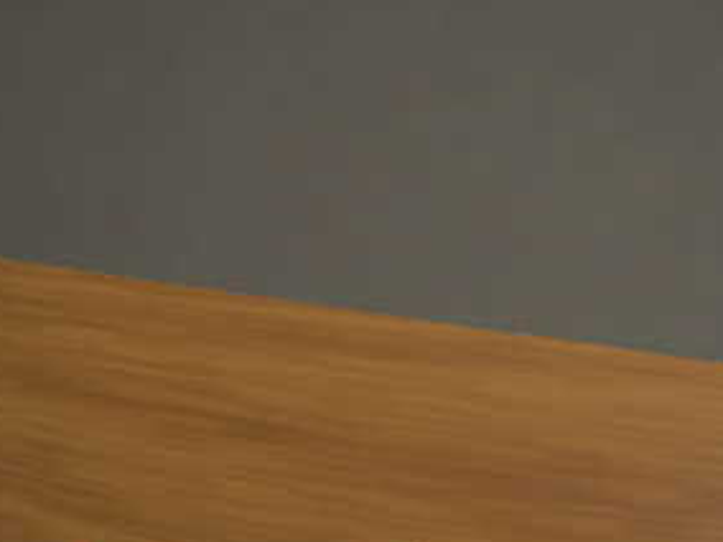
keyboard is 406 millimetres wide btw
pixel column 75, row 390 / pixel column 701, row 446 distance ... 136 millimetres
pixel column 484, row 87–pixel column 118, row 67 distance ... 849 millimetres
